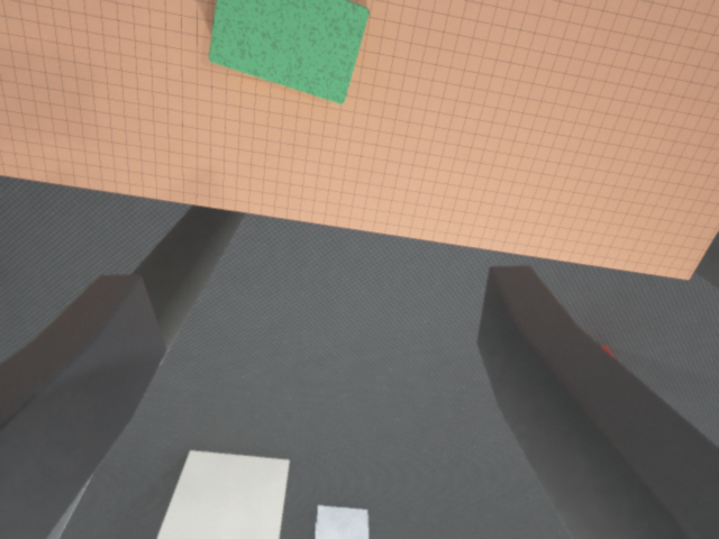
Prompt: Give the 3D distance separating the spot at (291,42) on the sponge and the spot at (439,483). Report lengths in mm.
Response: About 2035 mm

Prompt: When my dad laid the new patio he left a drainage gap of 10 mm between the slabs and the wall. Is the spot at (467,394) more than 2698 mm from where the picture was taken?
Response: No

